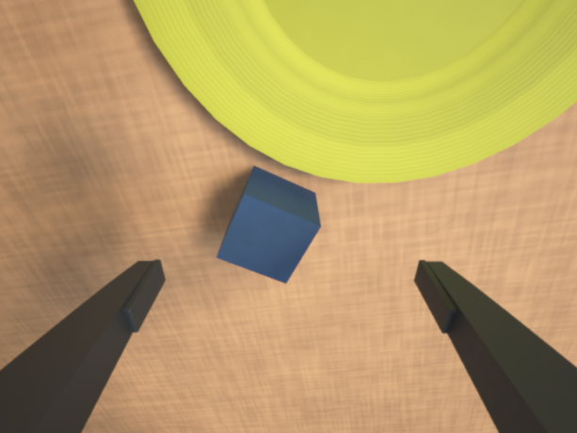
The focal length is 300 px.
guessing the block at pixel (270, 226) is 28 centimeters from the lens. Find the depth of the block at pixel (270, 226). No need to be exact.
14 centimeters
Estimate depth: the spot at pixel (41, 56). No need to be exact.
14 centimeters
